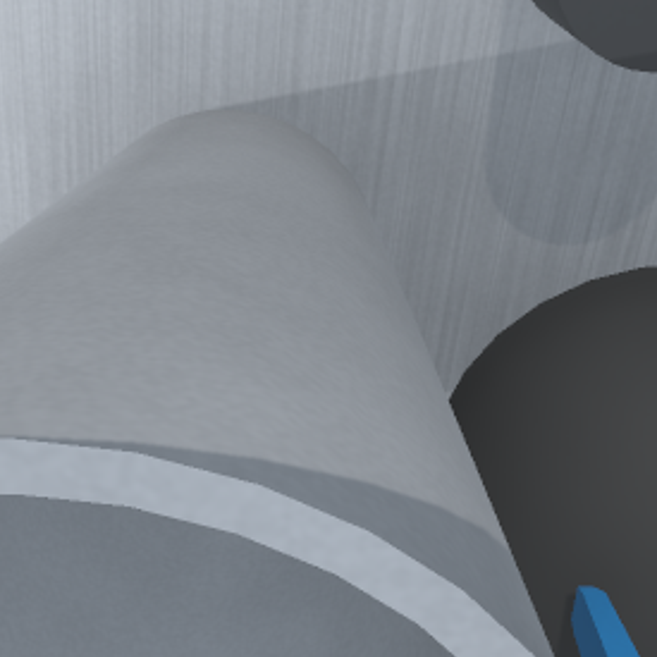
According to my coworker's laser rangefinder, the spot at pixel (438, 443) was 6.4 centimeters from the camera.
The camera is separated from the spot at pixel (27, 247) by 7.6 centimeters.
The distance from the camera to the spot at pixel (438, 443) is 6.4 centimeters.
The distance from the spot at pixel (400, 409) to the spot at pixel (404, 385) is 0.6 centimeters.
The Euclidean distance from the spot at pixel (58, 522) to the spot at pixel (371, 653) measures 4.4 centimeters.
